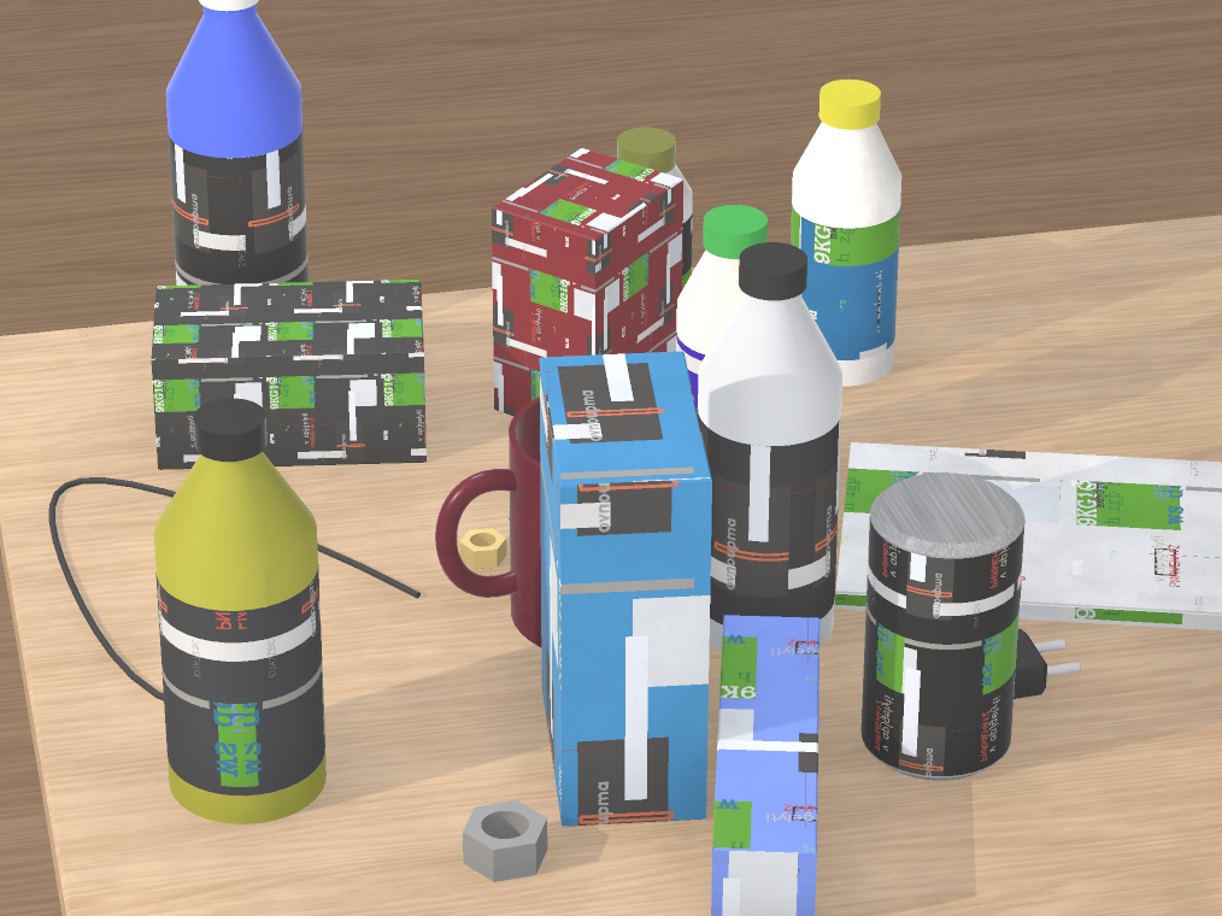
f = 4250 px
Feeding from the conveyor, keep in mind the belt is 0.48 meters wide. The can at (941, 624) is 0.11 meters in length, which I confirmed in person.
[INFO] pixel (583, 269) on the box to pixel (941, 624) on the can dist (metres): 0.27
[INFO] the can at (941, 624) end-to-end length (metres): 0.11
